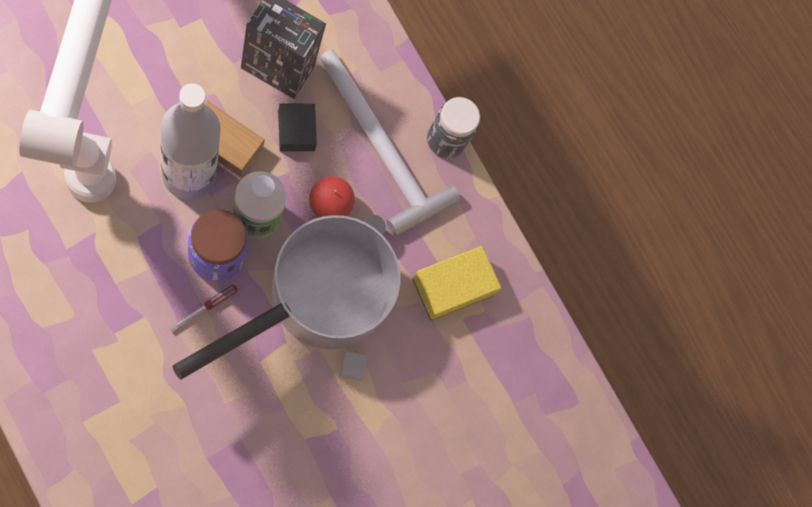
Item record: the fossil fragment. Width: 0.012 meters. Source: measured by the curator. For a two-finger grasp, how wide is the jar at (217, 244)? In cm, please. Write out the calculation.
Depth ≈ 171.0 cm
Edges: (188, 245), (247, 245)
Apparent size = 247 - 188 = 59 px
Focal length ≈ 1290 px
True size = depth × apparent size / focal length = 171.0 × 59 / 1290 = 7.8 cm
